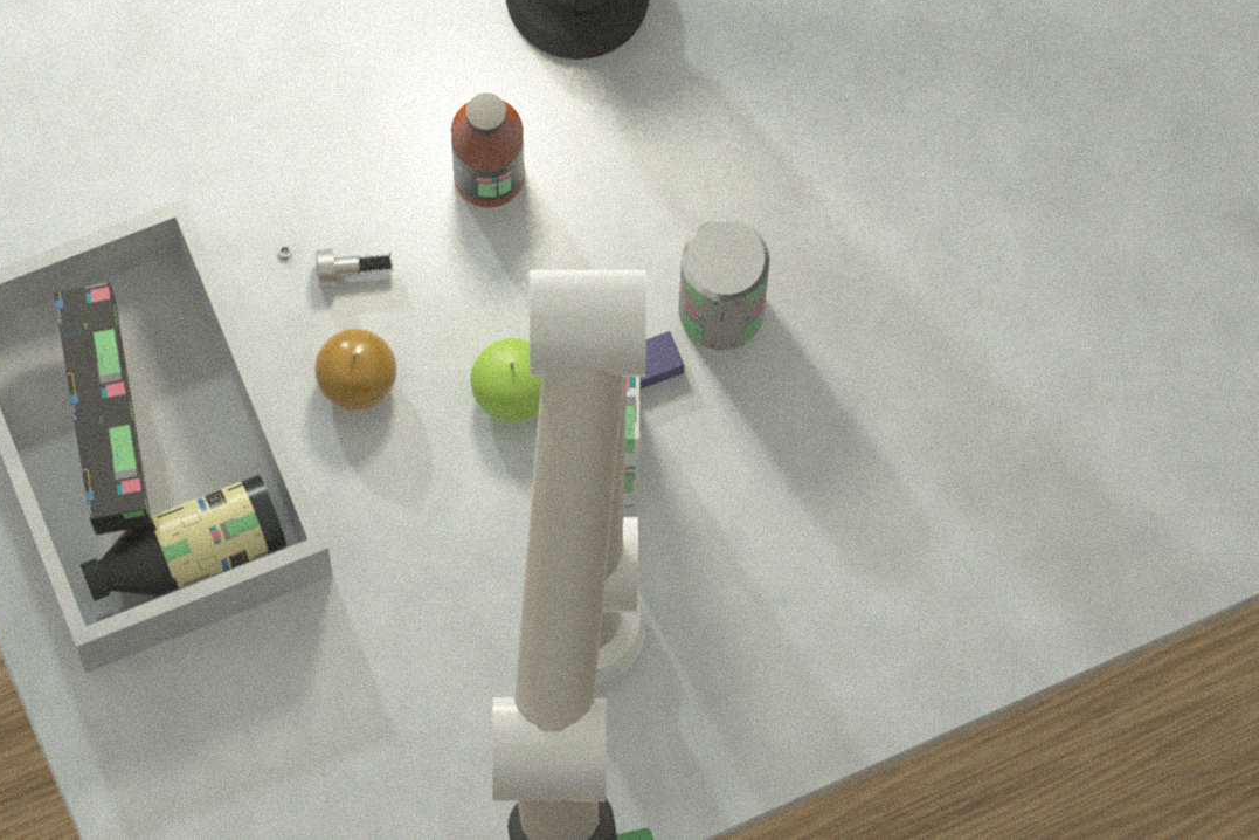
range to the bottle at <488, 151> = 3.83 m
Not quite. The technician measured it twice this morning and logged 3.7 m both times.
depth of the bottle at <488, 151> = 3.7 m
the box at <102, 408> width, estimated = 0.04 m
